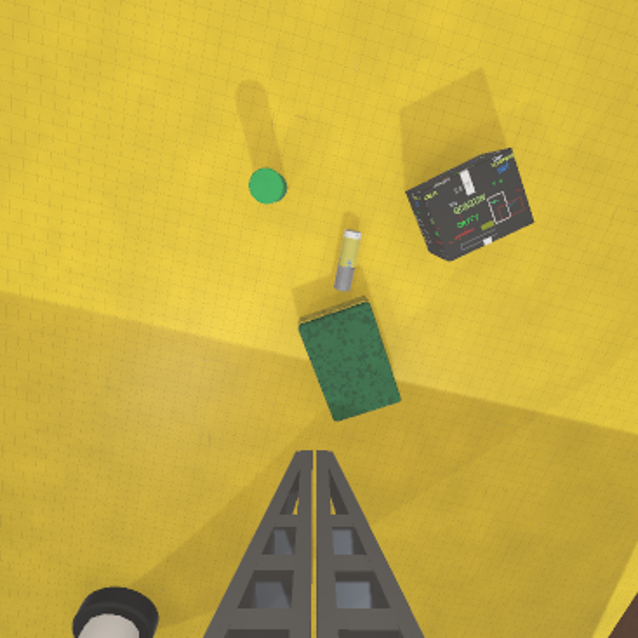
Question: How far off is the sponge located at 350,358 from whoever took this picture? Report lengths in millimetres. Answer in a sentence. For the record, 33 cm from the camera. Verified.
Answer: The camera depth at the sponge located at 350,358 is 330 mm.

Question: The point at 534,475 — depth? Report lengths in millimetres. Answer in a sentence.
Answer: The point at 534,475 has a depth from the camera of 405 mm.

